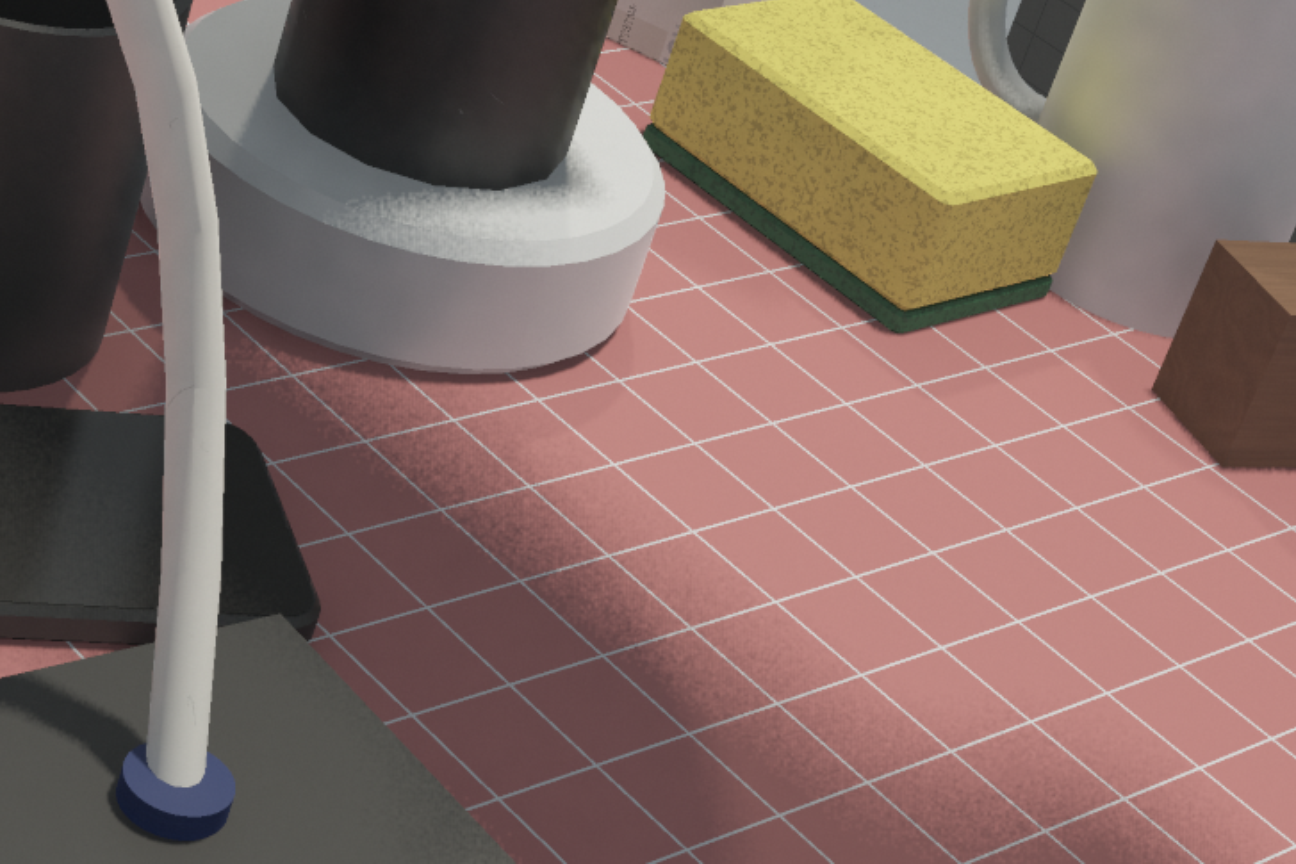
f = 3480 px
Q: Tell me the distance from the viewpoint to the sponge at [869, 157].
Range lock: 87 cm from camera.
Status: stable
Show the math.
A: Depth = 87.0 cm (your figure)
So the depth is 87.0 cm.
